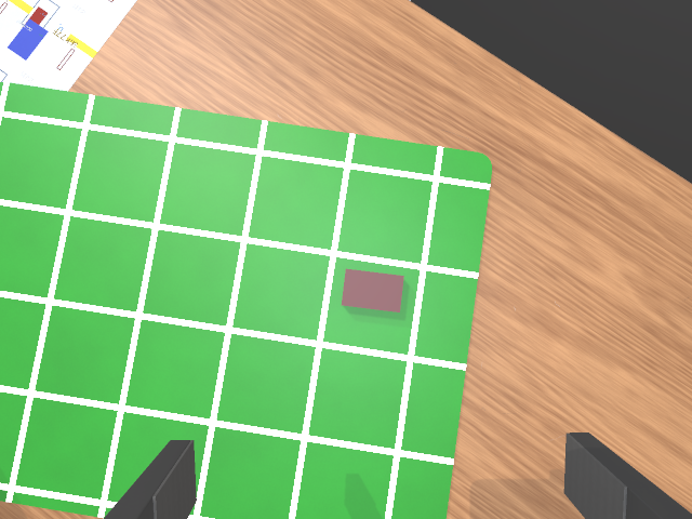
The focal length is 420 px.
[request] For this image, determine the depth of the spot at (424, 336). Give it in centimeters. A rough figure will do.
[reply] 23 centimeters
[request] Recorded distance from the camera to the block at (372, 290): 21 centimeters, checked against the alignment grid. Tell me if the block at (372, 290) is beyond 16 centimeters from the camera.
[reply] yes
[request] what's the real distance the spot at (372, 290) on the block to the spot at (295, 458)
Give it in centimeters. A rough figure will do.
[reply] 10 centimeters
